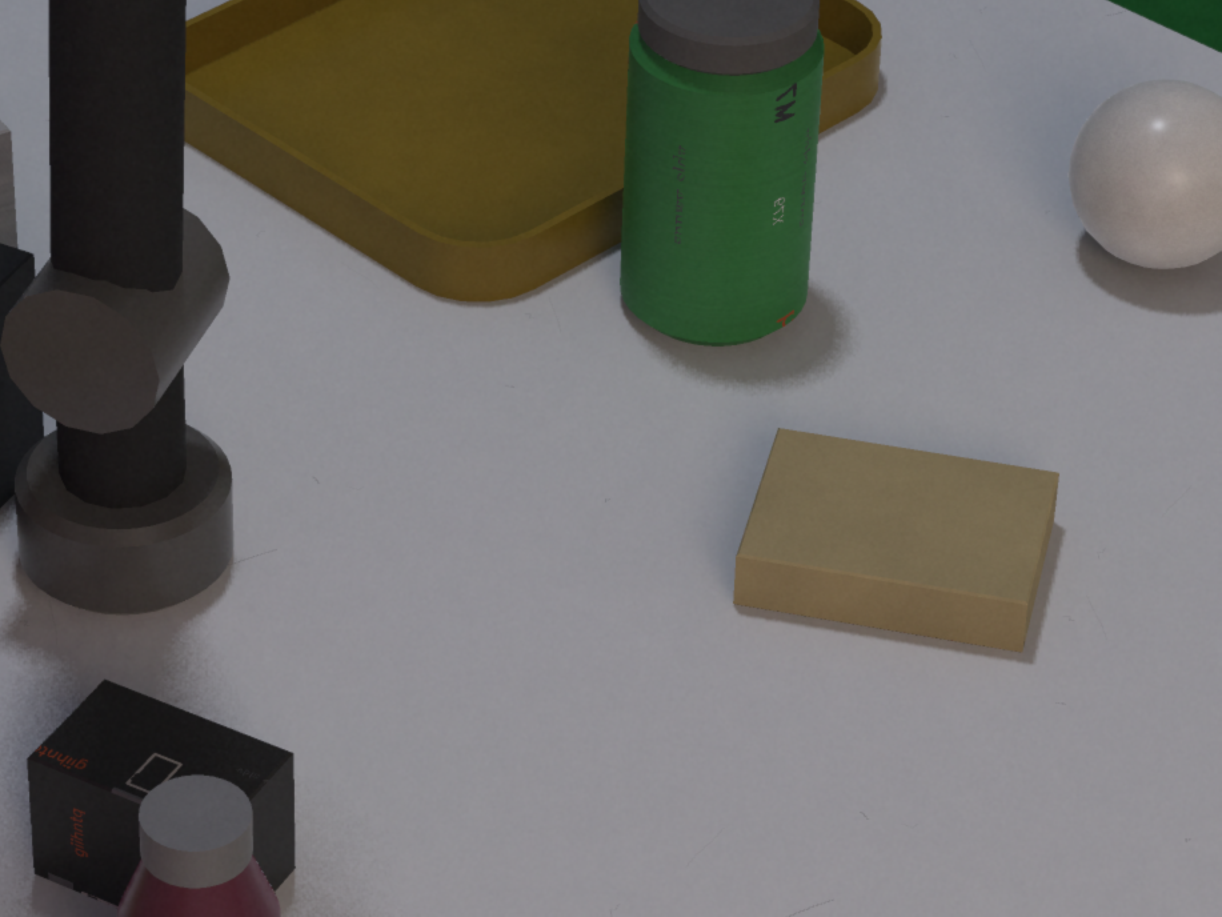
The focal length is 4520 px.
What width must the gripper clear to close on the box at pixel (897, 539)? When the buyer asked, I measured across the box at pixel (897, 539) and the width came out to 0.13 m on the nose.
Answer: 0.13 m wide.
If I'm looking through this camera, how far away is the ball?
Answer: The camera is 2.15 m from the ball.
